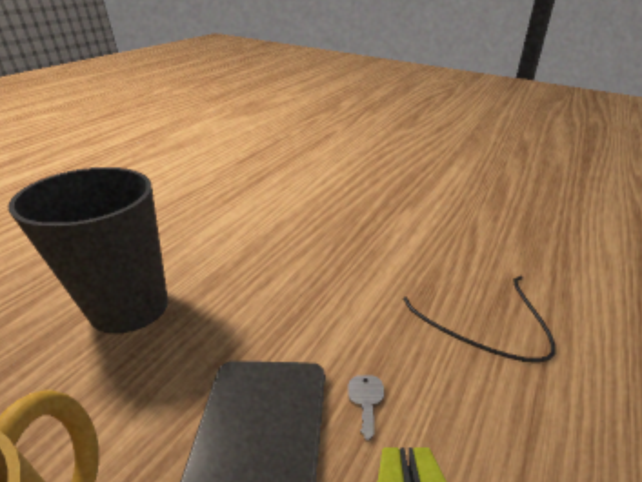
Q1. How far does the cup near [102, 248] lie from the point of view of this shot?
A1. 0.283 m.

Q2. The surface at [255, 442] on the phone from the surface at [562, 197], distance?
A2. 0.451 m.

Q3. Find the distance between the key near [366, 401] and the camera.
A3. 0.266 m.

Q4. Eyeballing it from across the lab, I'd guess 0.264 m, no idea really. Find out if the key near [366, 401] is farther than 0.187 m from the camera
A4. Yes.

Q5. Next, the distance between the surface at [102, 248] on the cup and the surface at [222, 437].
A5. 0.136 m.

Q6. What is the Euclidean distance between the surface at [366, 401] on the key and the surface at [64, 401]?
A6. 0.16 m.

